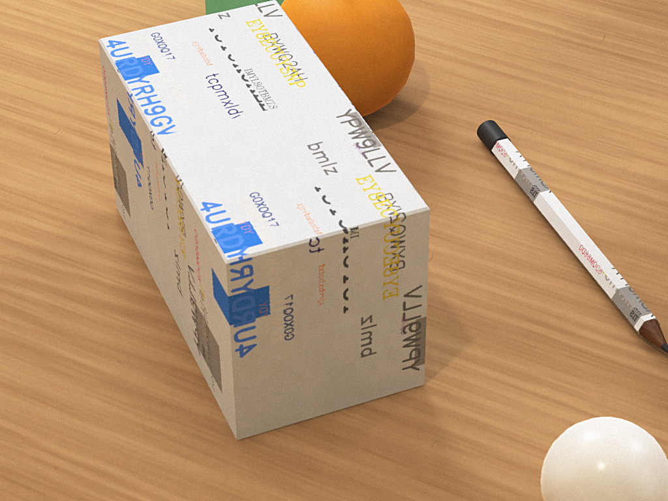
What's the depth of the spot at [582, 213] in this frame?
677 mm.
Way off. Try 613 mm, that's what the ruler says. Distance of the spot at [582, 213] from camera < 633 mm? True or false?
True.
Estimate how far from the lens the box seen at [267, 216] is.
500 mm.
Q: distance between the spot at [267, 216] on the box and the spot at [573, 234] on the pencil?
135 mm.
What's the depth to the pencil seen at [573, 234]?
592 mm.
